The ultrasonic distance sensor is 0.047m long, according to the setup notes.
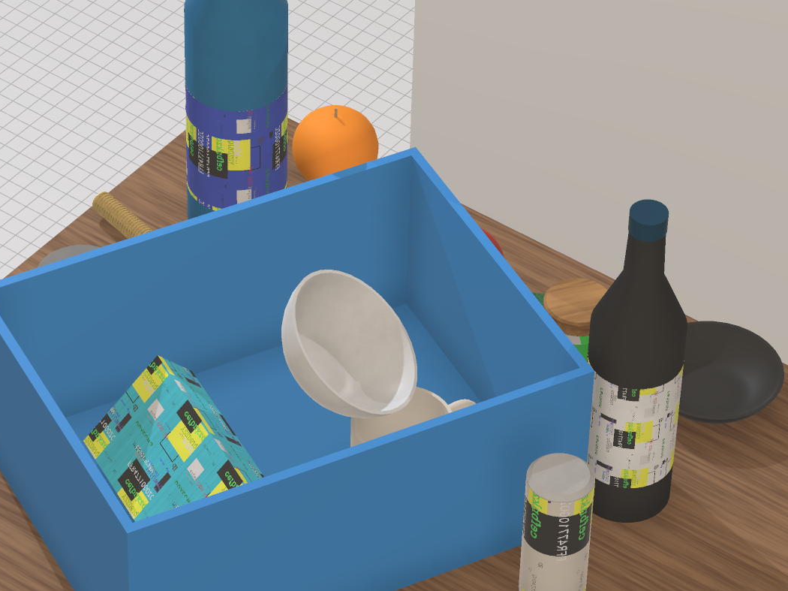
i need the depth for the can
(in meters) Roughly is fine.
2.9m
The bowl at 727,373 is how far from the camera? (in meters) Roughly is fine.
3.2m
